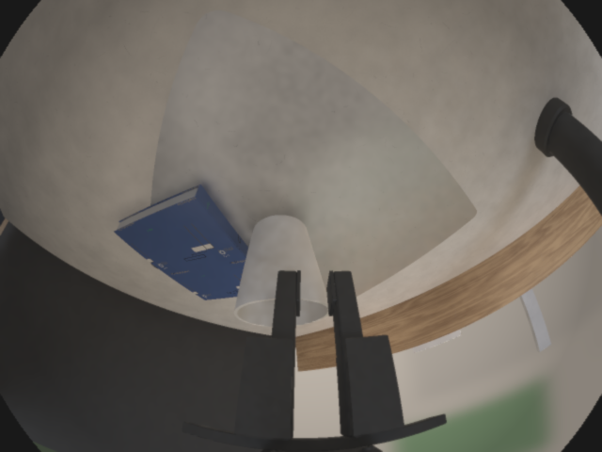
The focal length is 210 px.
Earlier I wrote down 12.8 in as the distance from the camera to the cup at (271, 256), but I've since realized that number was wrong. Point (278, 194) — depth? 8.1 in
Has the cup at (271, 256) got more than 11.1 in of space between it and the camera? no
